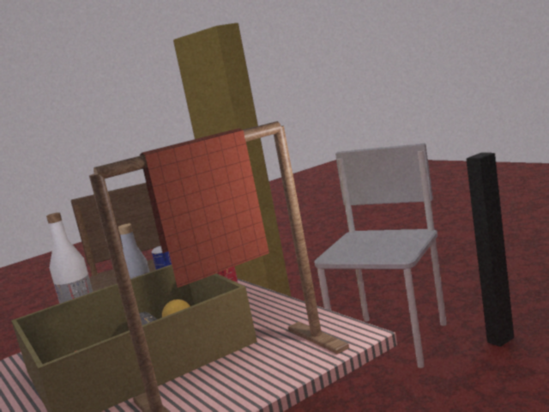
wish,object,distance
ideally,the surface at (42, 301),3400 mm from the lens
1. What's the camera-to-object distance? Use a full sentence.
Seen from the camera, the surface at (42, 301) lies at a depth of 4247 mm.
